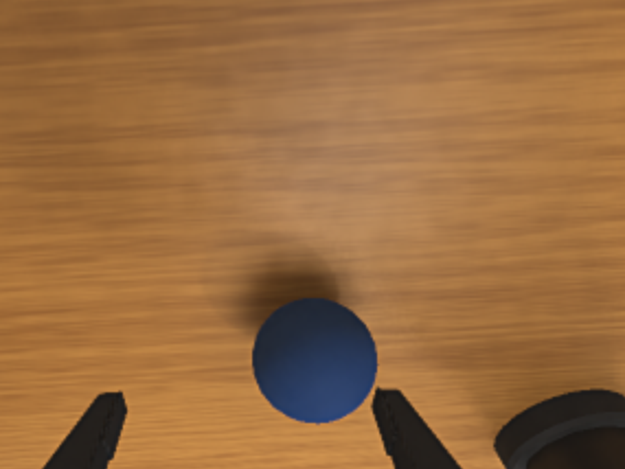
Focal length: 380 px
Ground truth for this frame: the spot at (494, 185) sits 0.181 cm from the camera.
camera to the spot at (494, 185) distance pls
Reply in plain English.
About 0.181 metres, going by the photo. Is 0.181 cm a typo?
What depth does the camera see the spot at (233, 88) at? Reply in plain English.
The camera is 0.142 metres from the spot at (233, 88).
